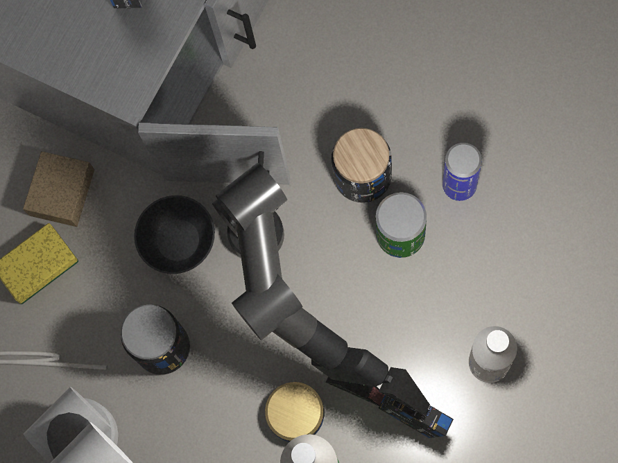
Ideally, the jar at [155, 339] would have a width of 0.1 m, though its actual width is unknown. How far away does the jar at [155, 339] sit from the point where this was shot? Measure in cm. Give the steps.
Physical size ~ 8.1 cm
Opposite edges: (134, 359), (176, 318)
Apparent size = sqrt((176 - 134)**2 + (359 - 318)**2) = 59 px
Focal length ~ 1410 px
Distance from the camera = focal length * physical size / apparent size = 1410 * 8.1 / 59 = 193.6 cm
